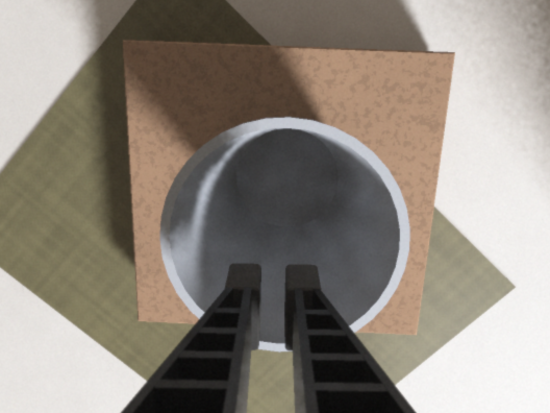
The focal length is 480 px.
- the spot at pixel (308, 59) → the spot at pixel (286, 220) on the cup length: 7.5 cm
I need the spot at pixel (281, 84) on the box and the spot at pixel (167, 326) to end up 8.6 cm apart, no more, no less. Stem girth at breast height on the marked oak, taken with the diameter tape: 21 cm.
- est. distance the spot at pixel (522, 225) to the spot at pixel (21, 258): 29.5 cm
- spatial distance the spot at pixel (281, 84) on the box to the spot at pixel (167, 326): 16.9 cm
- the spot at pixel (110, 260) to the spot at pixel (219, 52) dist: 14.5 cm
